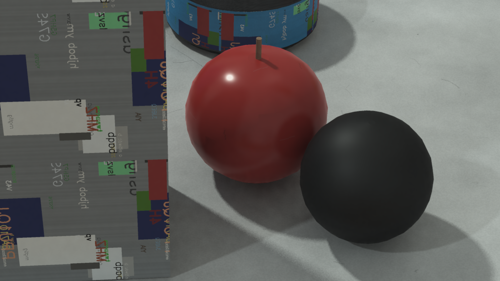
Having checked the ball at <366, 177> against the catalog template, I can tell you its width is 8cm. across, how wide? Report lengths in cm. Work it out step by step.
Physical size ≈ 8.0 cm, as given
There's nothing to calculate: the width is 8.0 cm.
